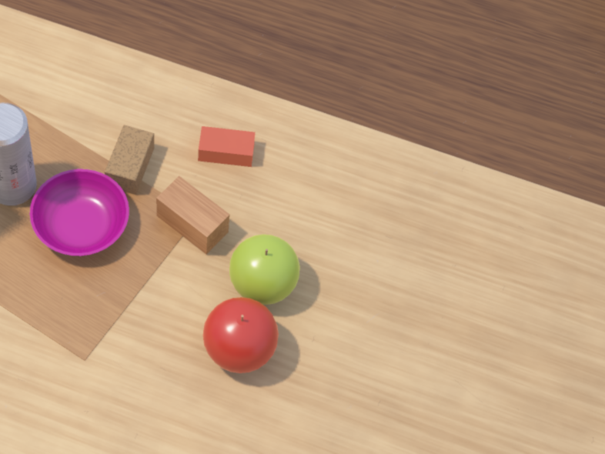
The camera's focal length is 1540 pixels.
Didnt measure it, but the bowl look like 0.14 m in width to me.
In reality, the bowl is 0.11 m wide.
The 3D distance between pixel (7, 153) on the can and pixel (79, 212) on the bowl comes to 0.13 m.
